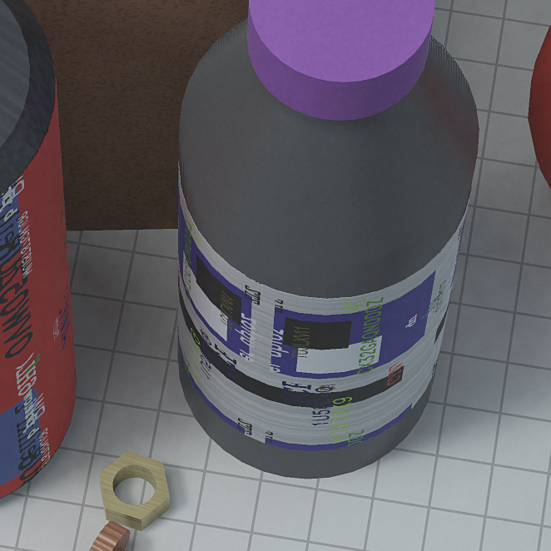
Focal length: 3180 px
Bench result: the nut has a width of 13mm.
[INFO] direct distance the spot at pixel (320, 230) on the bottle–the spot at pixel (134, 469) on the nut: 108mm.
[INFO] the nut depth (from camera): 633mm.
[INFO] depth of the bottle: 541mm.
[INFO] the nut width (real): 13mm.
